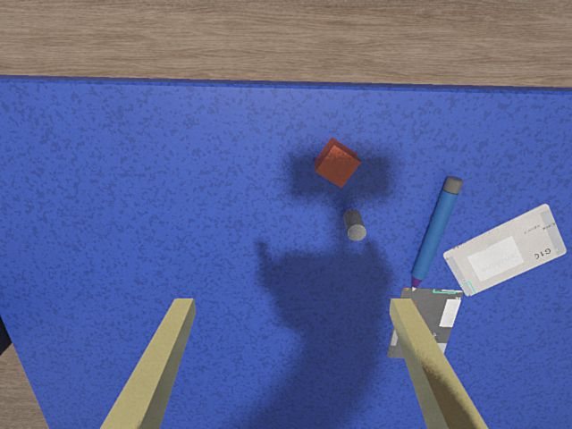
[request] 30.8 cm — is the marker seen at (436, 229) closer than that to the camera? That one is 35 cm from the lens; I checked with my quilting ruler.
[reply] no
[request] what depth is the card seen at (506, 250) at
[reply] approx. 37.3 cm
